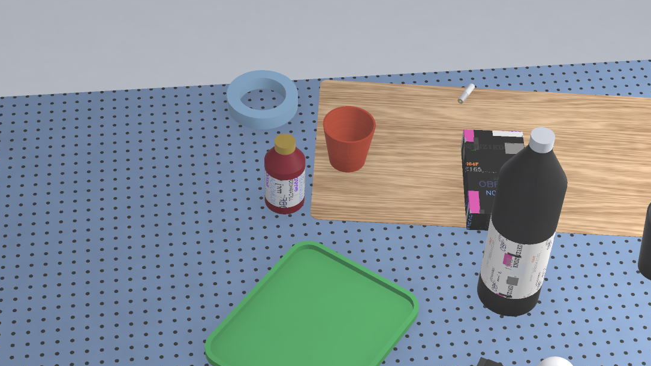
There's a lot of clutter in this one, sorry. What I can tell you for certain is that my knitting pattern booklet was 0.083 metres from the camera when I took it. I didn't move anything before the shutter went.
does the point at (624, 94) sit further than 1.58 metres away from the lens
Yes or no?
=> Yes.
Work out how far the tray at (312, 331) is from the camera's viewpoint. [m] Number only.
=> 1.67
